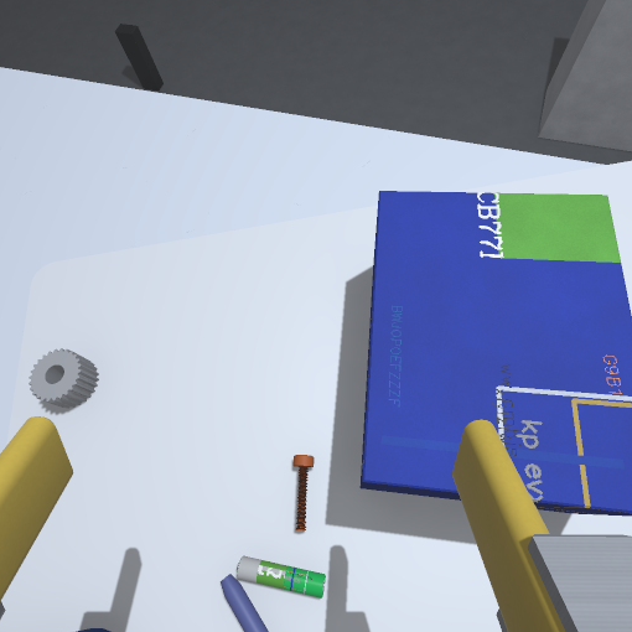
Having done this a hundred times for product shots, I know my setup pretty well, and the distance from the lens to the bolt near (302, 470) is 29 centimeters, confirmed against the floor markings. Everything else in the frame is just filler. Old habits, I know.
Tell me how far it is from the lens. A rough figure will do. 29 centimeters
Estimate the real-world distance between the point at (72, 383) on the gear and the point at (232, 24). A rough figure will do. 261 centimeters
